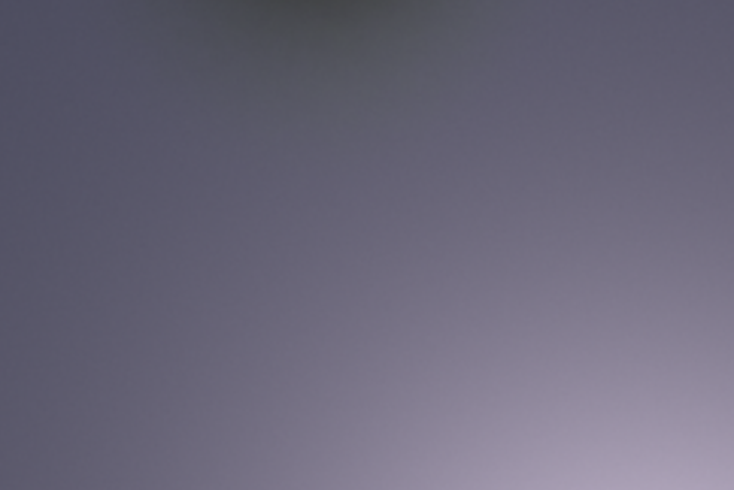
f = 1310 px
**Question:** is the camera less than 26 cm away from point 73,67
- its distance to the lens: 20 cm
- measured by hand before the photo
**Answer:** Yes.

